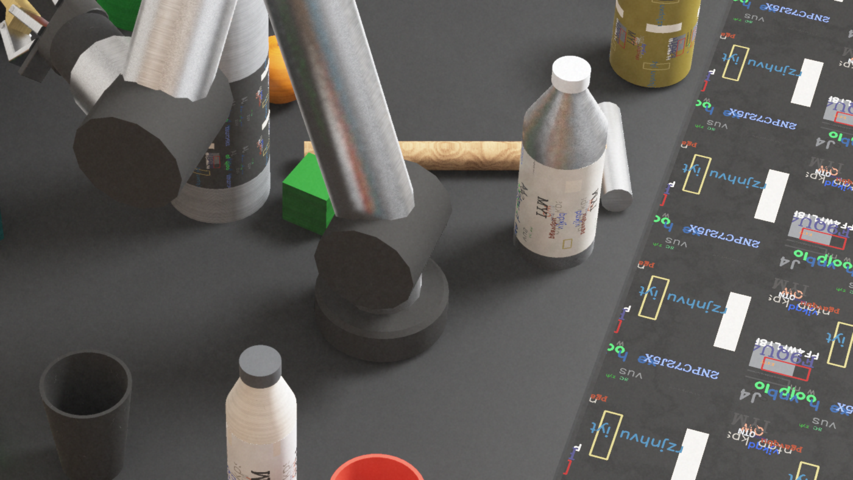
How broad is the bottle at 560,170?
around 0.2 feet
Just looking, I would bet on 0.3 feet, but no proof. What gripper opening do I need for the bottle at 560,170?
around 0.2 feet
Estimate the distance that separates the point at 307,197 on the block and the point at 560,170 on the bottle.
around 0.7 feet
